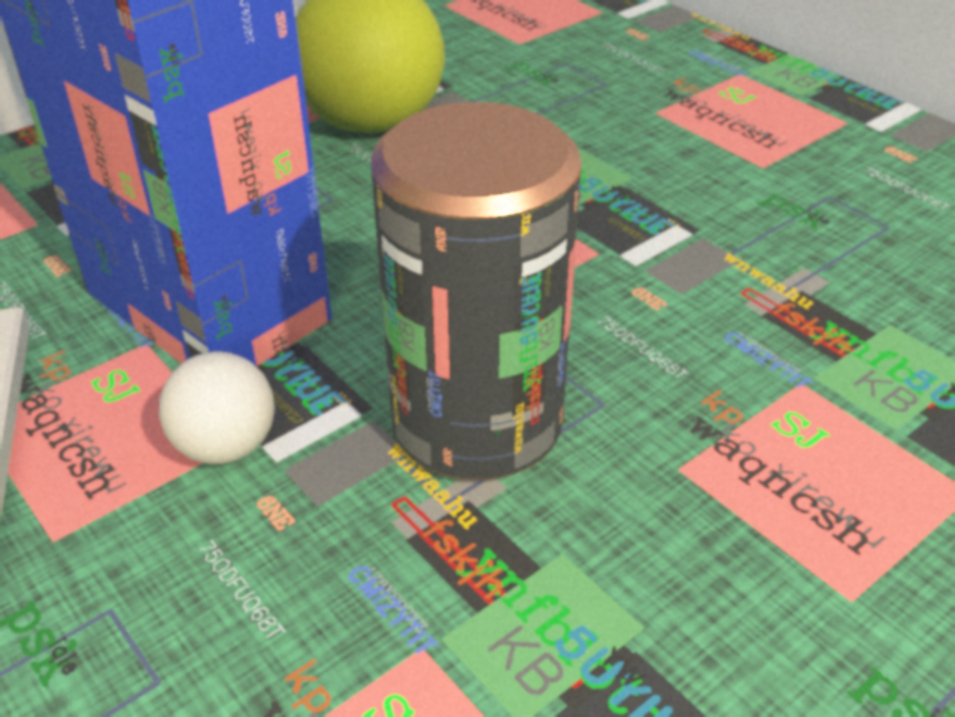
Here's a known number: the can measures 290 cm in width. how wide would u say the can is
That 290 cm doesn't fit this picture. I'd estimate 6.3 cm.
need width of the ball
~4 cm.
